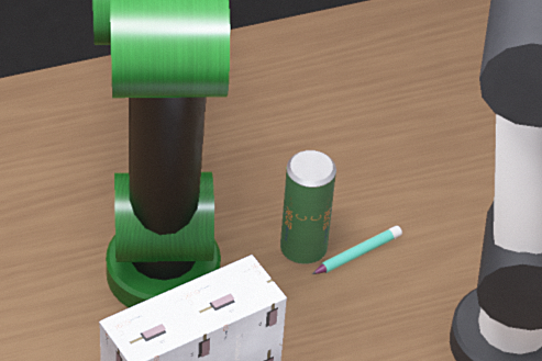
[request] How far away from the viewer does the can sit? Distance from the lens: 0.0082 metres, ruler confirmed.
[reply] 0.0082 metres can't be right. It looks like about 2 metres.
